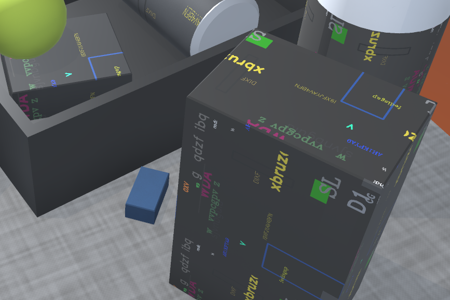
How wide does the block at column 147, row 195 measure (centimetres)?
2.2
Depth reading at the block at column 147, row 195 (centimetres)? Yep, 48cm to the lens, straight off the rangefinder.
48
